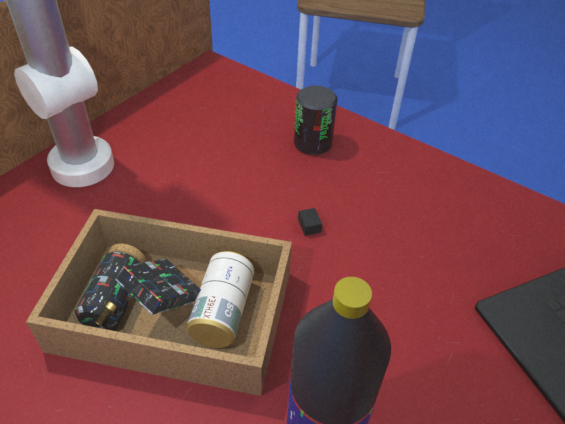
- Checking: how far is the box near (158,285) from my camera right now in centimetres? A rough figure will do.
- About 69 centimeters from the camera.
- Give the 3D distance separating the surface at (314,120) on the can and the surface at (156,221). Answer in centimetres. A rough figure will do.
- 34 centimeters
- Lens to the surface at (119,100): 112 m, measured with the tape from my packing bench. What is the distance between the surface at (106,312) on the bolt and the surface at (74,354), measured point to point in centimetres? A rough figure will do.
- Straight line: 7 centimeters.
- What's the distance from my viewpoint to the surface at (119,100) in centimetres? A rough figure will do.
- About 112 centimeters, going by the photo. Is 112 m a typo?
